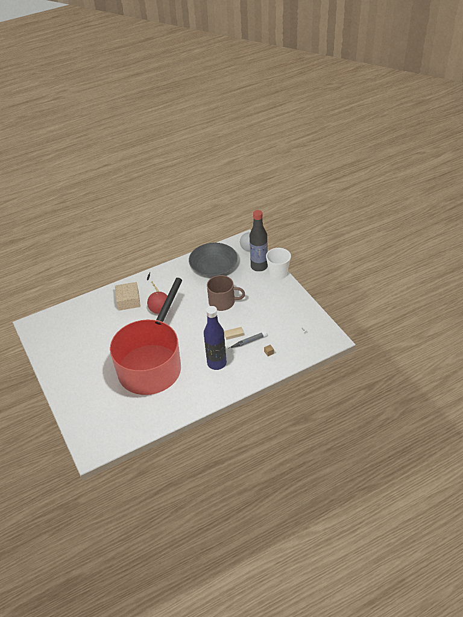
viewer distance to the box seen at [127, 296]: 7.3 feet
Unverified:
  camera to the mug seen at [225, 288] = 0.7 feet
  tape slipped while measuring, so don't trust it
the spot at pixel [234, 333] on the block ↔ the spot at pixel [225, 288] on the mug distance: 0.7 feet
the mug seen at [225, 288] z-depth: 7.4 feet
